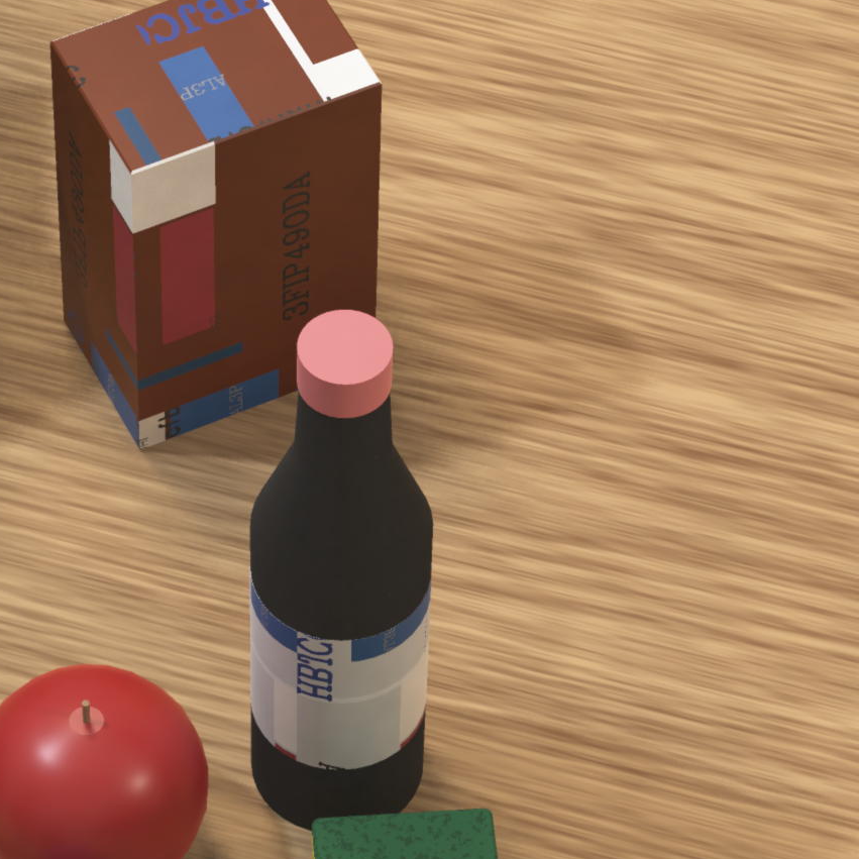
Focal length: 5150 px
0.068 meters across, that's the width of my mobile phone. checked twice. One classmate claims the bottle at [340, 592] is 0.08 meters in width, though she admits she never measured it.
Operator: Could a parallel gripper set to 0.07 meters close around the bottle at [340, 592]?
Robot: Yes.
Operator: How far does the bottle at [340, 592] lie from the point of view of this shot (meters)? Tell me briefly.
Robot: 1.66 meters, roughly.
